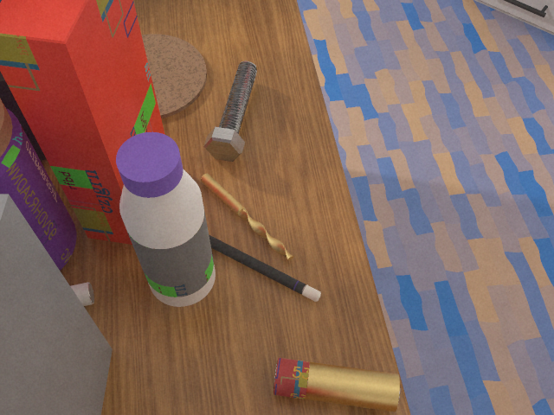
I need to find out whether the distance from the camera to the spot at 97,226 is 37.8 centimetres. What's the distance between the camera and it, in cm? 38.8
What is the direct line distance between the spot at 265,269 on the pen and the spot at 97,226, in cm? 11.3
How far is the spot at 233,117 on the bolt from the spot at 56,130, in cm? 16
